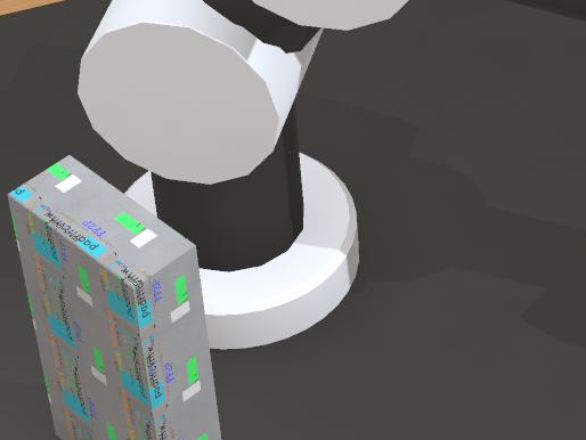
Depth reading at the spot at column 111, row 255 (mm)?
1090 millimeters
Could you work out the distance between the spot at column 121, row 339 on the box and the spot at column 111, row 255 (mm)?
48 millimeters
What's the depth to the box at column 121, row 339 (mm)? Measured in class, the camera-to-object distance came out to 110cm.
1100 millimeters
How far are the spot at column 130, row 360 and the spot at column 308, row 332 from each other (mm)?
189 millimeters
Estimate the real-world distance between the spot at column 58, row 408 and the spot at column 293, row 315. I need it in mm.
139 millimeters
